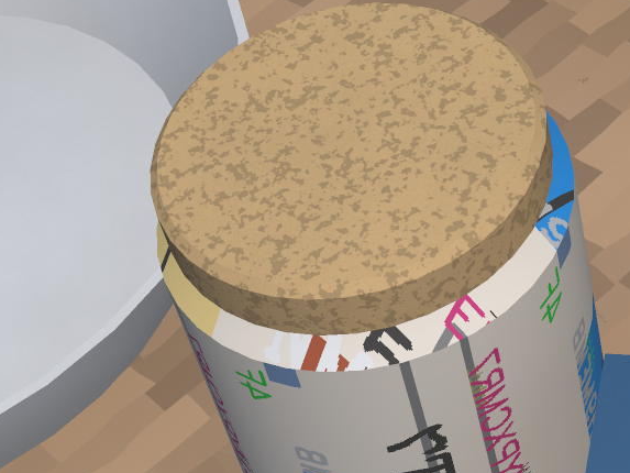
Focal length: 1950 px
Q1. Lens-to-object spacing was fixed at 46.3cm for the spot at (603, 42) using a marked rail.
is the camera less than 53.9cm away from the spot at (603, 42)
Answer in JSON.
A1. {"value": true}

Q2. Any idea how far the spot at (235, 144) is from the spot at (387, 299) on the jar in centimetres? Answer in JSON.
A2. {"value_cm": 4.2}

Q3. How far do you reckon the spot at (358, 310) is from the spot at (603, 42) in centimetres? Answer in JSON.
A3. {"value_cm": 18}

